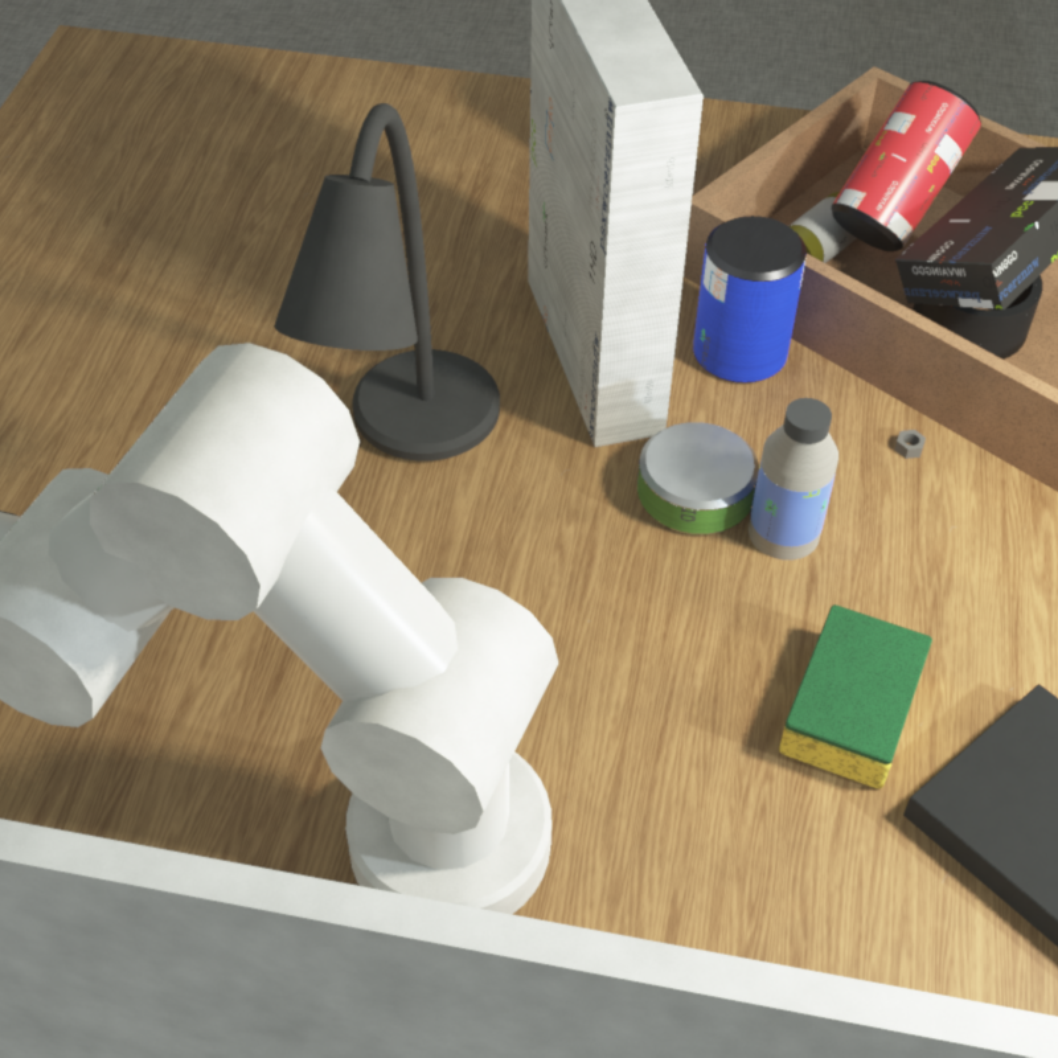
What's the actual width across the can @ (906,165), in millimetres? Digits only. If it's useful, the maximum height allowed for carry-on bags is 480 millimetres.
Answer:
64
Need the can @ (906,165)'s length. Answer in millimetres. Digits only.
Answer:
131
